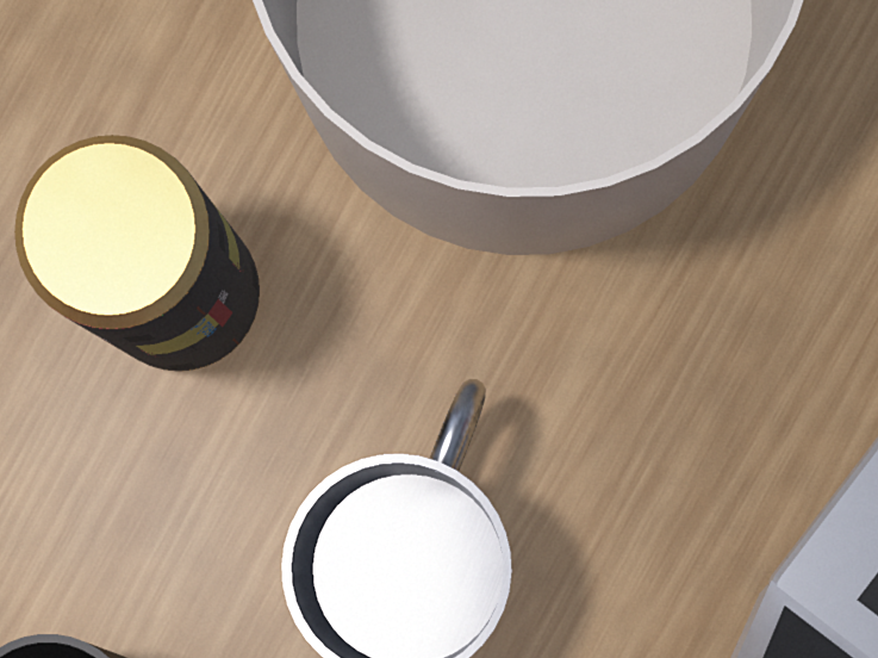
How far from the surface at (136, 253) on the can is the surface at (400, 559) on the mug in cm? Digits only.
17.6
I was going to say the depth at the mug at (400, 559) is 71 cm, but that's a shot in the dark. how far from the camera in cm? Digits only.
65.8
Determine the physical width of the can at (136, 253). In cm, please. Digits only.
6.2
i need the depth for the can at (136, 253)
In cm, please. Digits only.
54.2
